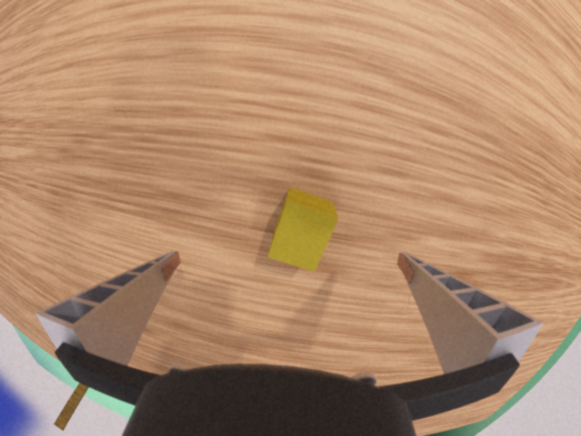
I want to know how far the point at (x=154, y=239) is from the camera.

18.3 cm

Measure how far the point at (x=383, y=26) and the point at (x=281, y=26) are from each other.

6.4 cm

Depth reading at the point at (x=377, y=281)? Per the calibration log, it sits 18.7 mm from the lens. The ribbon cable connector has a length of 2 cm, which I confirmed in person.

18.7 mm can't be right. It looks like about 18.7 cm.

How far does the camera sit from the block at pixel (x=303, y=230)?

14.1 cm

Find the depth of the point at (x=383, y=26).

11.9 cm

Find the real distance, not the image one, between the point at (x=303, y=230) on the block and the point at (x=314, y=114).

7 cm

